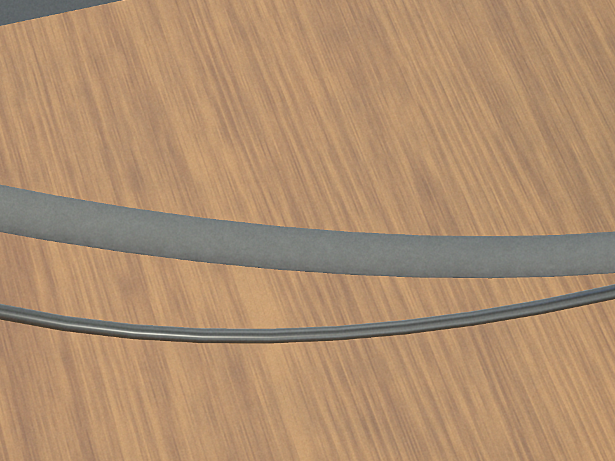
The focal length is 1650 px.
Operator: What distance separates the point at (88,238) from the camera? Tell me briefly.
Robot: 47.5 centimetres from the camera.
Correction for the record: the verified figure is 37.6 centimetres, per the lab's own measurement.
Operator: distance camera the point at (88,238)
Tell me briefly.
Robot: From what you told me, 37.6 centimetres.
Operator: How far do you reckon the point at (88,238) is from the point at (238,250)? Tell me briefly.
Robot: I get 3.6 centimetres.
